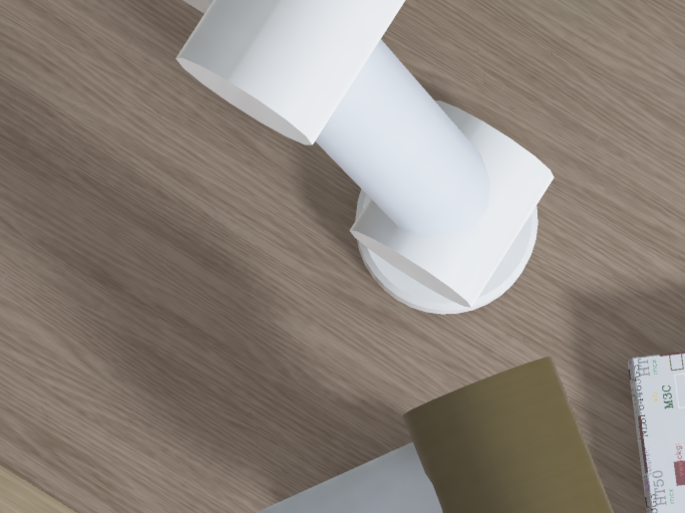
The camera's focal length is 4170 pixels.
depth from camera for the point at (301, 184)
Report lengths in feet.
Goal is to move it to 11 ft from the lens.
8.9

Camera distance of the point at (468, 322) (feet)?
8.9

